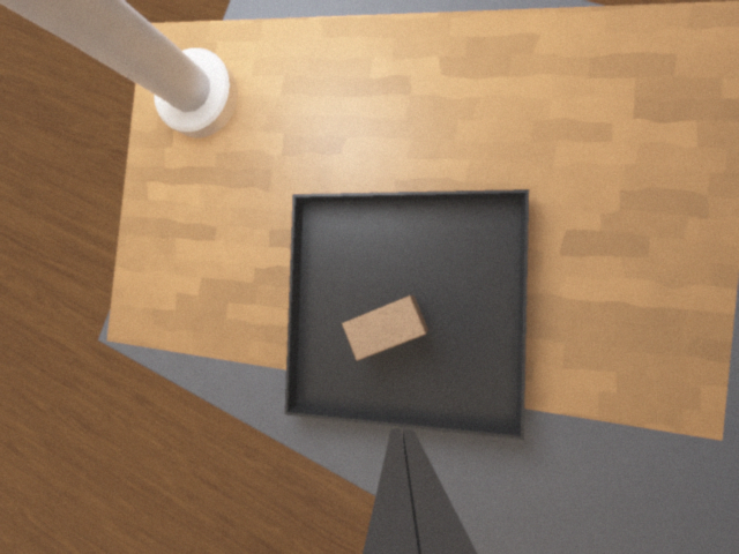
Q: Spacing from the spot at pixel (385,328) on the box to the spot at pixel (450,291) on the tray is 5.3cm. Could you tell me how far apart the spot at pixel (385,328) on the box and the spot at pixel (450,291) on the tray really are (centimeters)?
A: 5.3
